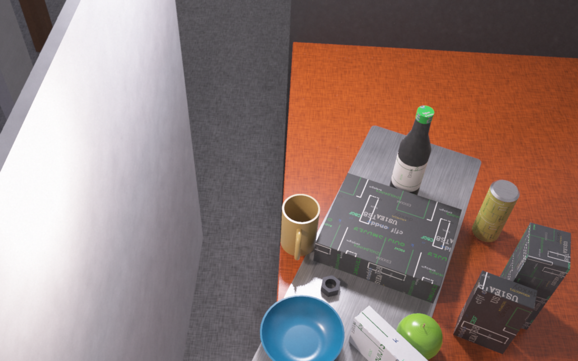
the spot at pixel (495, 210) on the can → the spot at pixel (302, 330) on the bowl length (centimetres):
42
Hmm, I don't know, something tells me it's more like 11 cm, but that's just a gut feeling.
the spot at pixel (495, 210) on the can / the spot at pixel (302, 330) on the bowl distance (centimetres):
42
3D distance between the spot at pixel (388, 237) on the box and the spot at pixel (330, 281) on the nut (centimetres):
13
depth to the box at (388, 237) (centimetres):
112
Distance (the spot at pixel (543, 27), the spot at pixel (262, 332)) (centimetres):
106
